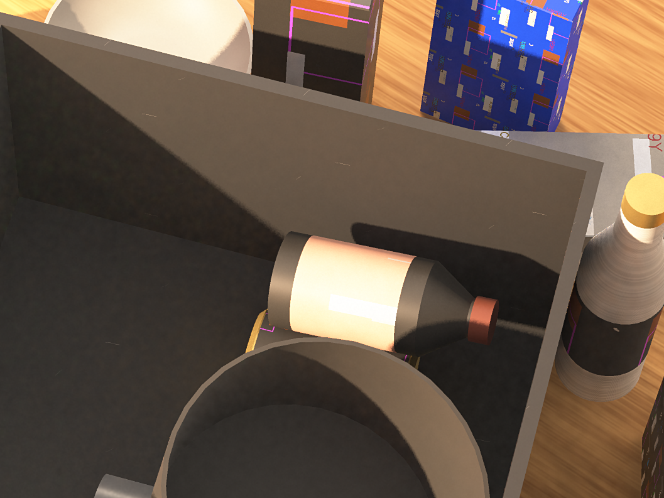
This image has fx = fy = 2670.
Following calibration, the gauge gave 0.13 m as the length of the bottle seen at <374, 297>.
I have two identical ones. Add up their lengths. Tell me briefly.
That comes to 0.26 m.
